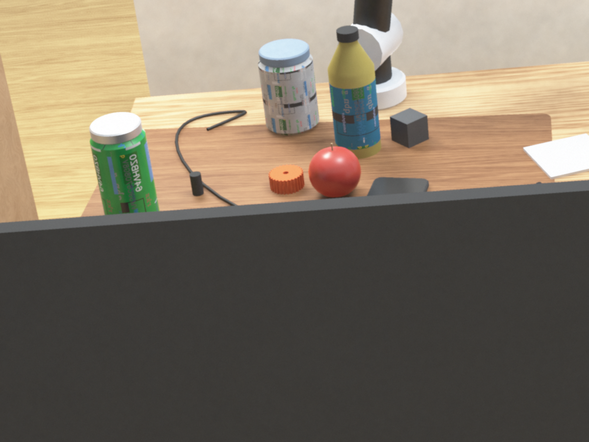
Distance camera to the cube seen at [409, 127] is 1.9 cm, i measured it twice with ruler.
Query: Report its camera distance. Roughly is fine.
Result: That 1.9 cm doesn't fit this picture. I'd estimate 1.9 metres.
